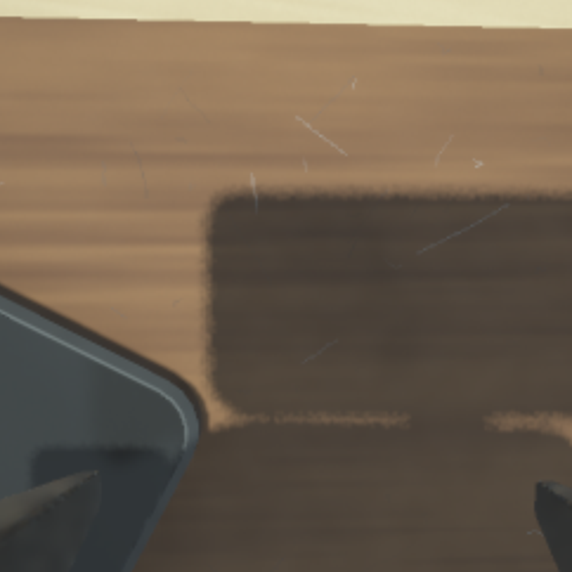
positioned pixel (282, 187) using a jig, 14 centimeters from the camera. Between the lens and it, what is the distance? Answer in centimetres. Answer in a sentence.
The camera is 14 centimeters from pixel (282, 187).

